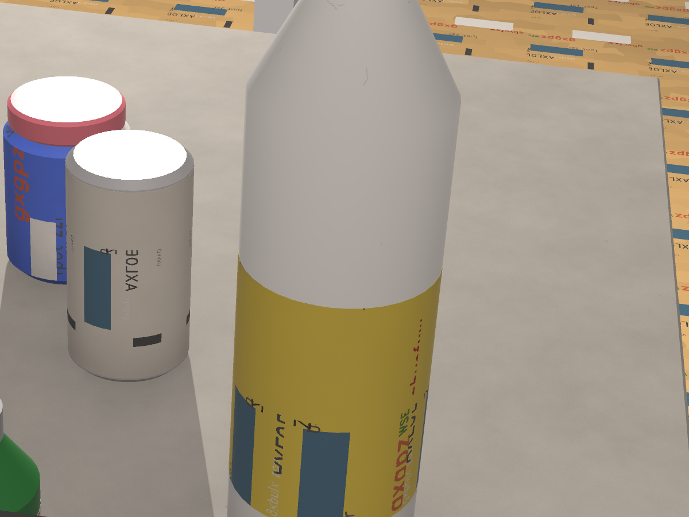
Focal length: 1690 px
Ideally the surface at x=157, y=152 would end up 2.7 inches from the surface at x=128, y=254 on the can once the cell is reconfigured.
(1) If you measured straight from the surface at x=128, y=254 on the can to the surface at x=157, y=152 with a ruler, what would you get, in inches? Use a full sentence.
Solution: The segment joining the surface at x=128, y=254 on the can and the surface at x=157, y=152 has a length of 2.2 inches.
